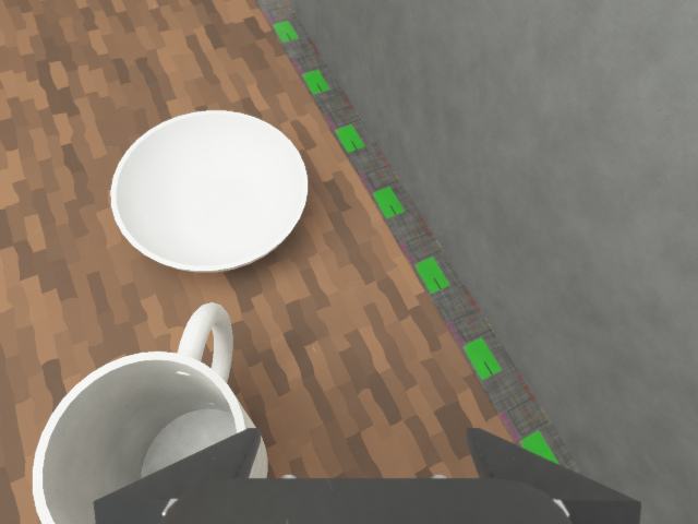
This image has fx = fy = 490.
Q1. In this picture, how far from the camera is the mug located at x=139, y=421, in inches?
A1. 9.3 inches

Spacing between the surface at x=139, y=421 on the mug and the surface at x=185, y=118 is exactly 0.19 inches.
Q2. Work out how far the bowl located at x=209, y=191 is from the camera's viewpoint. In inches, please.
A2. 13.5 inches

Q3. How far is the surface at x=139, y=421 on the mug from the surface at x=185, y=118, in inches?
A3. About 7.8 inches, going by the photo. Is 0.19 inches a typo?

